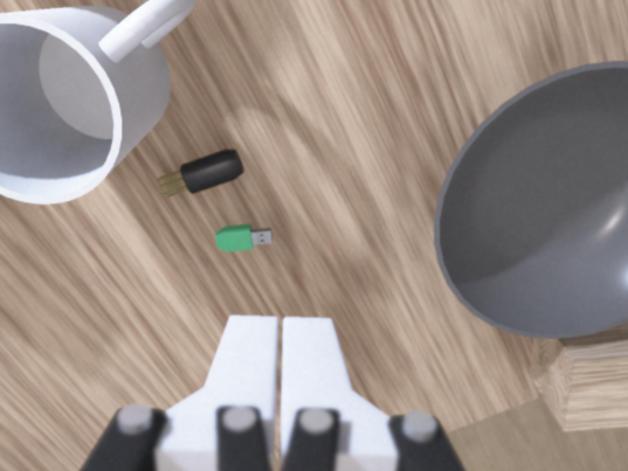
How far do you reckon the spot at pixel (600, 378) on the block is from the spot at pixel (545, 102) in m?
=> ~0.161 metres
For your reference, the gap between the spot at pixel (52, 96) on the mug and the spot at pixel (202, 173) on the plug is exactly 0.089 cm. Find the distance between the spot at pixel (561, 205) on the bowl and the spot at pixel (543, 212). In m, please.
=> ~0.011 metres
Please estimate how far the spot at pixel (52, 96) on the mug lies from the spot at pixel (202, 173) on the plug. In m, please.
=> Roughly 0.089 metres. The 0.089 cm figure must have the wrong number or unit.
